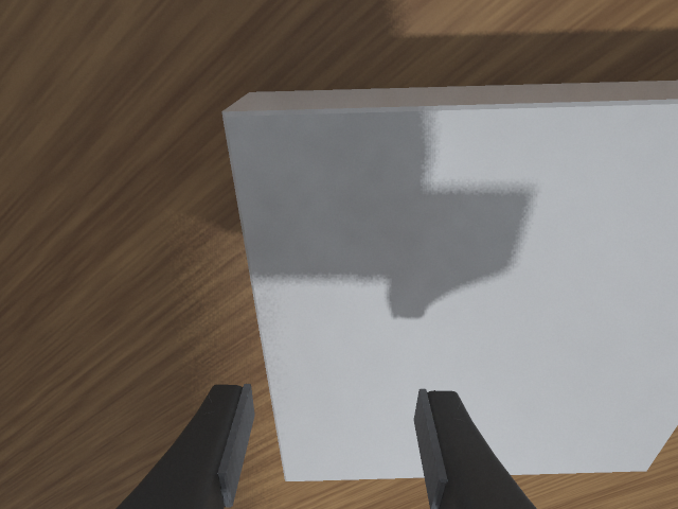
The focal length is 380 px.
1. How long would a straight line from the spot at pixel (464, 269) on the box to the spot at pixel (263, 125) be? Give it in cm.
around 5.9 centimetres
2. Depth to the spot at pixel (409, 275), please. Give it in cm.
around 9.6 centimetres
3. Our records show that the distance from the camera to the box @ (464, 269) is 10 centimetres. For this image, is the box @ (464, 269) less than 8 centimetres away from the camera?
no
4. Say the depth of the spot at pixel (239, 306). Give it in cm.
around 14.6 centimetres
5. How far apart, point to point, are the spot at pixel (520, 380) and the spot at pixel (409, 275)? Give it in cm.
around 5.7 centimetres
